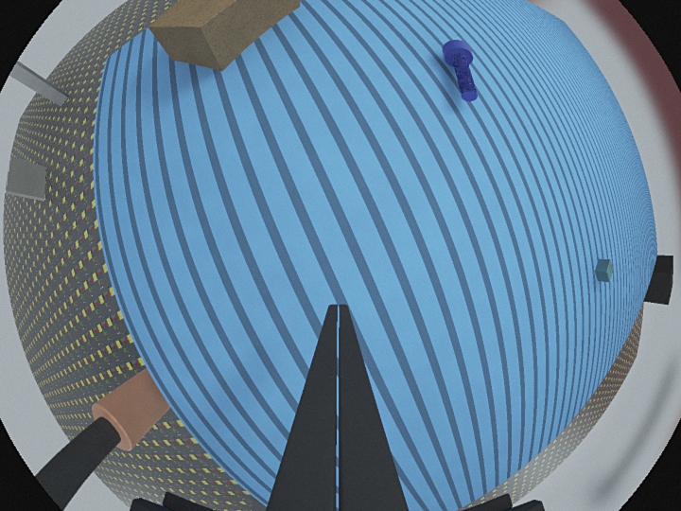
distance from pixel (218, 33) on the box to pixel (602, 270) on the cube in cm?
62.9
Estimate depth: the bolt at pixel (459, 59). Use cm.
18.4
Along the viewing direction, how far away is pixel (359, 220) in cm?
20.1
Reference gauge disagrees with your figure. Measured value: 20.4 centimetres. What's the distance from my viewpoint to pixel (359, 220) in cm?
20.4
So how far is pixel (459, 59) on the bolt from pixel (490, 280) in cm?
26.6
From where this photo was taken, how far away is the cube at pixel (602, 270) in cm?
22.1
